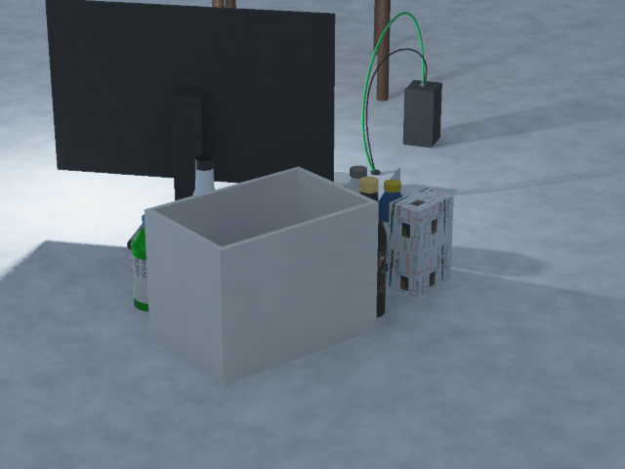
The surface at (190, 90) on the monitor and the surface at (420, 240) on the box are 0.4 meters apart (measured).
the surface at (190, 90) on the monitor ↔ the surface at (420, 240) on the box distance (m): 0.4
